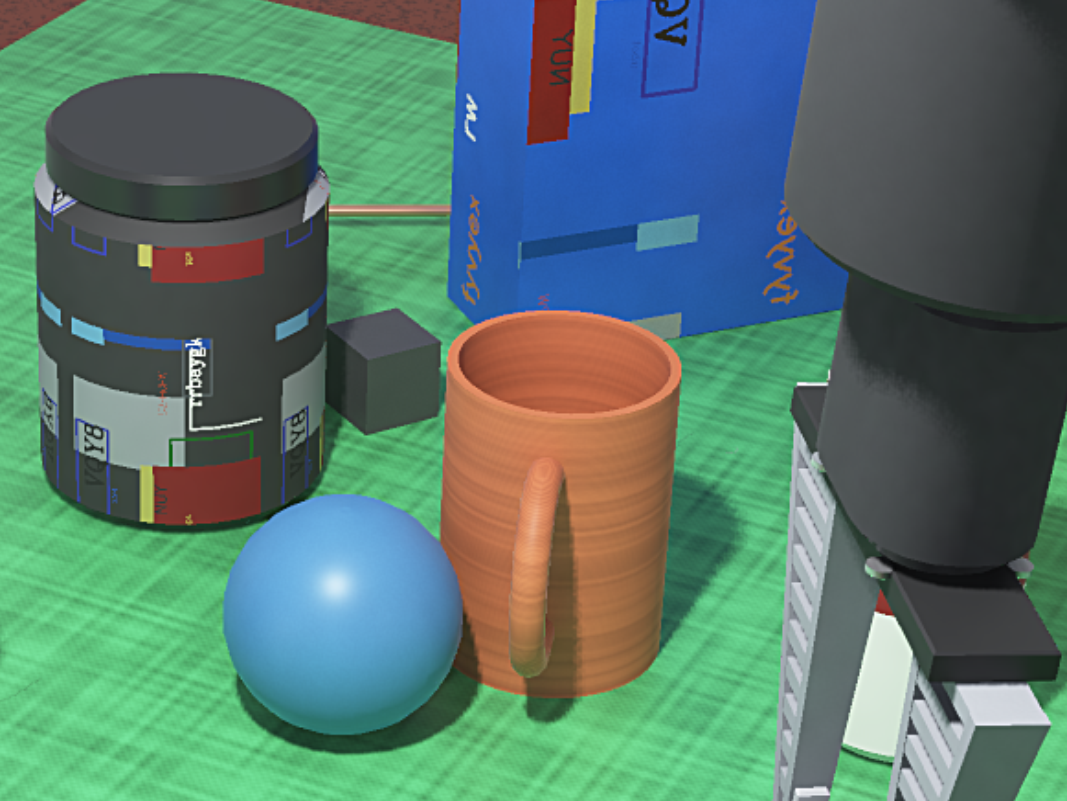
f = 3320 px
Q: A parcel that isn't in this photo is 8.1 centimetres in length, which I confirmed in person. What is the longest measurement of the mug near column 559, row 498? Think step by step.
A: Distance from the camera ≈ 95.4 cm
Endpoints: (549, 697), (566, 312)
Span in pixels = √((566 − 549)² + (697 − 312)²) = 385 px
Actual span = distance from the camera × span in pixels / focal length = 95.4 × 385 / 3320 = 11.1 cm
